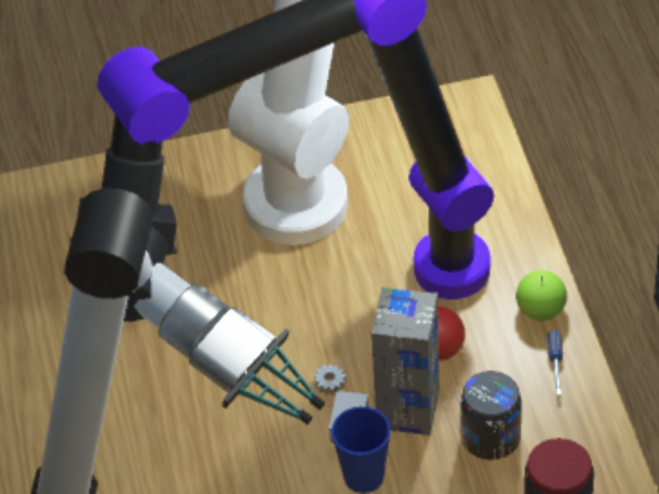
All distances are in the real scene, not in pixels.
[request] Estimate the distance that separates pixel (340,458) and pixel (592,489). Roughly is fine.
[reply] Approx. 1 foot
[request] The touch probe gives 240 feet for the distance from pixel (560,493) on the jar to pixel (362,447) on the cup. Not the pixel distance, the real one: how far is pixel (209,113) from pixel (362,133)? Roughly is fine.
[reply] Approx. 3 feet
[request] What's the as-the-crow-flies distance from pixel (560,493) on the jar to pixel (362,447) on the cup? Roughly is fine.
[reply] I think there's been a mix-up: it looks like 1 foot, not 240 feet.
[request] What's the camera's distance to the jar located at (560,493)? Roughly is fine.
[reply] Approx. 9 feet
